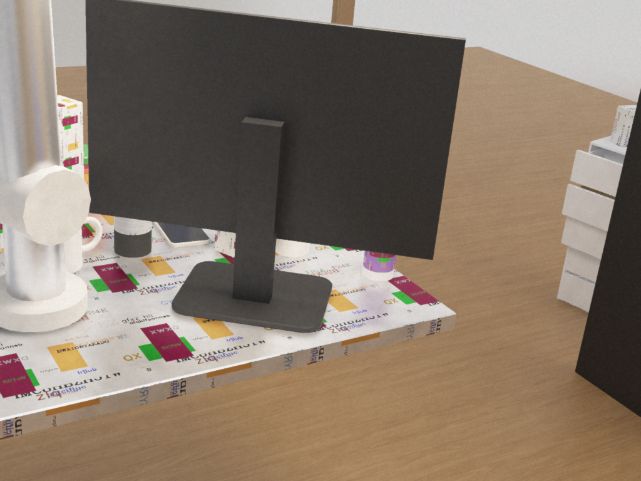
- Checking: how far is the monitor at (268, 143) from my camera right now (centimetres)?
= 124.7
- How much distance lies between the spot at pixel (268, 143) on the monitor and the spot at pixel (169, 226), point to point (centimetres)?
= 39.1
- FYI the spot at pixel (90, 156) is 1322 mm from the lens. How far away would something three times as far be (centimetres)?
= 396.6
